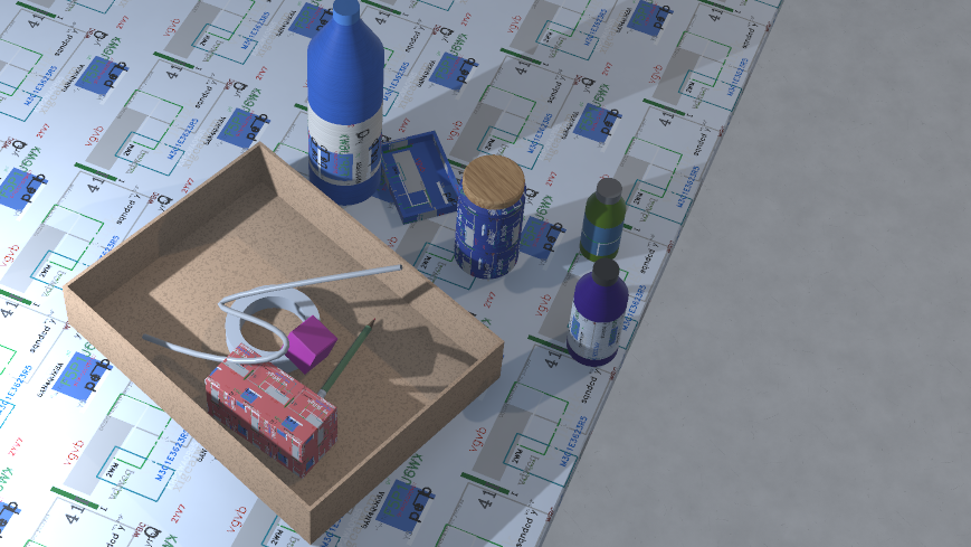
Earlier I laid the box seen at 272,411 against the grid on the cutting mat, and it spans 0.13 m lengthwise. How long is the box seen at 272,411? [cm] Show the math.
Real size = 13.0 cm, as given
No estimate is needed, so the answer is 13.0 cm.
